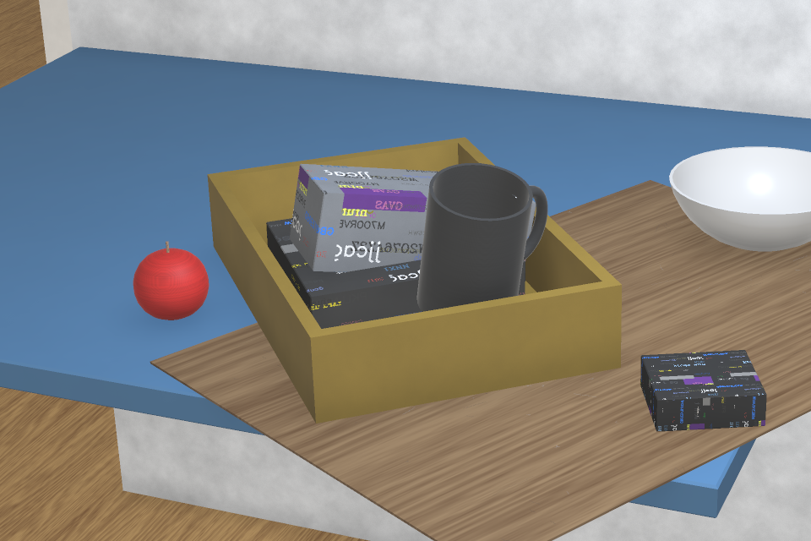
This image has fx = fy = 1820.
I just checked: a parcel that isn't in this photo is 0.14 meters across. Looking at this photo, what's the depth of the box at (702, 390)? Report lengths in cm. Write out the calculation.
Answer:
Actual size ≈ 9.3 cm
Opposite edges: (643, 393), (763, 387)
Size in pixels = √((763 − 643)² + (393 − 387)²) = 120 px
Depth = focal length × actual size ÷ size in pixels = 1820 × 9.3 ÷ 120 = 141.1 cm
